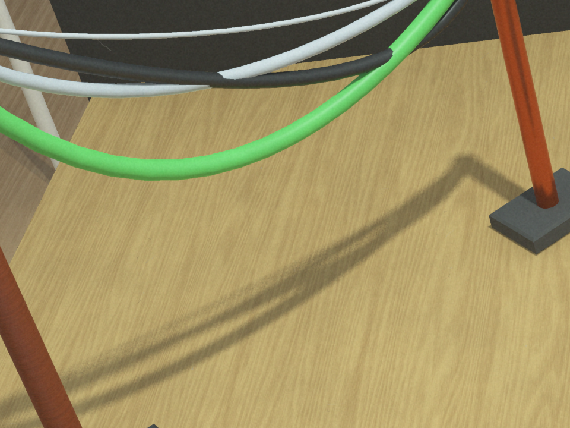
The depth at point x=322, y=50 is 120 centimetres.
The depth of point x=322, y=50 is 120 centimetres.
